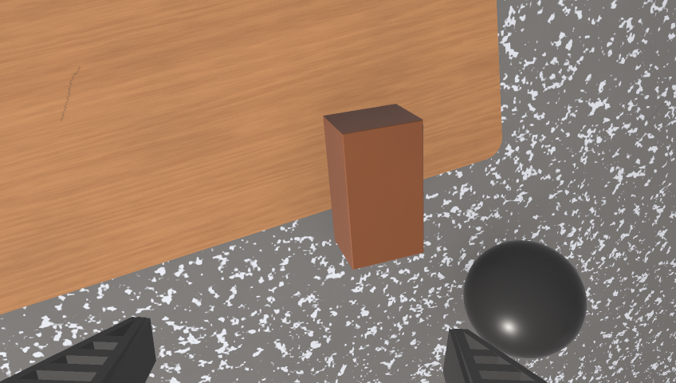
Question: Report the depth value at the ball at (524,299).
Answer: It's about 255 millimetres away.

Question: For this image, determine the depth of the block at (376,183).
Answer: Estimated at 227 millimetres.

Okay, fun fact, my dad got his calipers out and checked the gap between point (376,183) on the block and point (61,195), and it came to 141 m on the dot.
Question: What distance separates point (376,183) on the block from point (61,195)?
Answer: That 141 m doesn't fit this picture. I'd estimate 141 millimetres.

